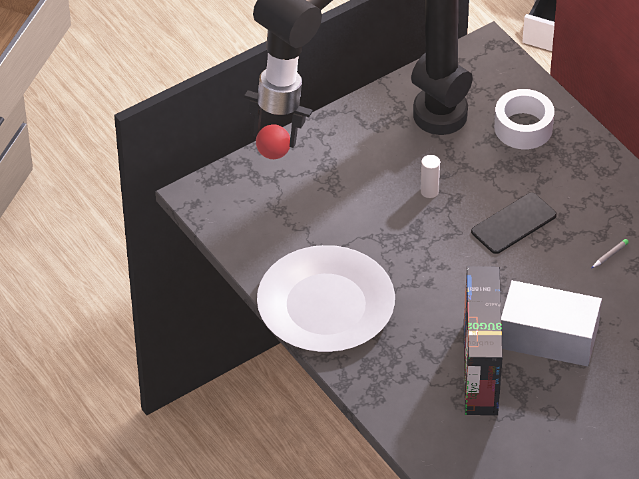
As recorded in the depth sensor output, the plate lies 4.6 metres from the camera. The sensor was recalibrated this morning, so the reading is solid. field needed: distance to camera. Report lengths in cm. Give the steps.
Distance from the camera = 460.0 cm (your figure)
No estimate is needed, so the answer is 460.0 cm.
